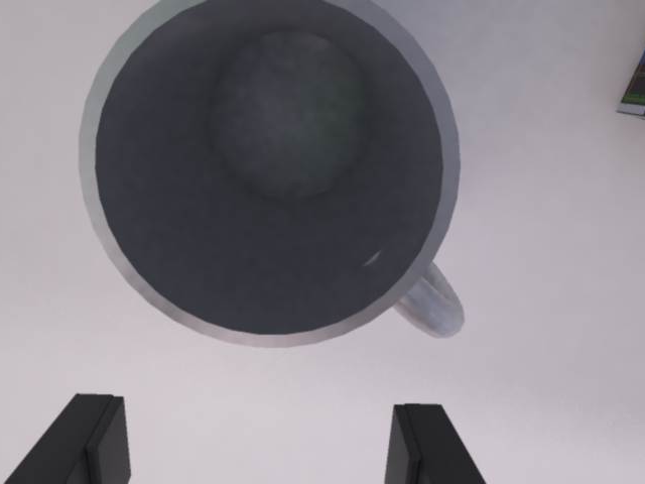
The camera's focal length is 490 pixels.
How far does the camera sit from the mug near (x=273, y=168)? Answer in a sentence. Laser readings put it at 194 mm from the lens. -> That's 194 mm.
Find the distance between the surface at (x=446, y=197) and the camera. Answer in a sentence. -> The depth is 90 mm.
